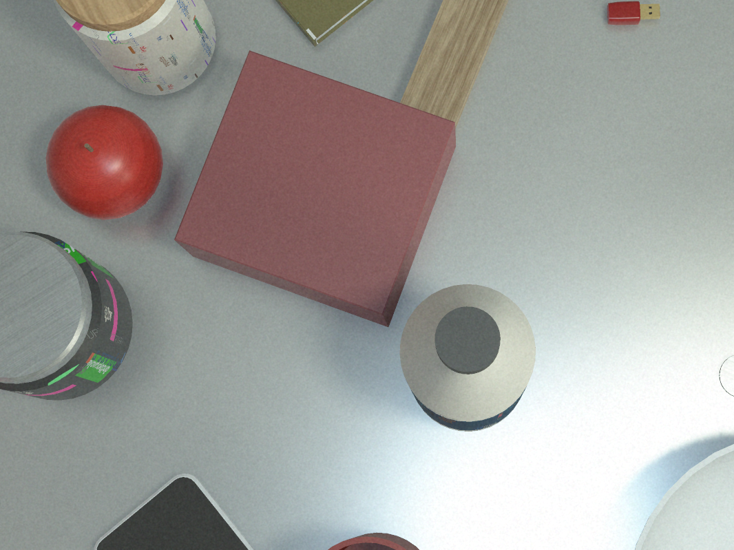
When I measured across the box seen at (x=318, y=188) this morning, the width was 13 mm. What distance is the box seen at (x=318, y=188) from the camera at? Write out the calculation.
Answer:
13 mm can't be right, so I'll go by the picture.
Physical size ≈ 12.8 cm
Edge pixels: (210, 148), (425, 226)
Size in pixels = √((425 − 210)² + (226 − 148)²) = 229 px
Focal length ≈ 1440 px
Distance = focal length × physical size ÷ size in pixels = 1440 × 12.8 ÷ 229 = 80.5 cm
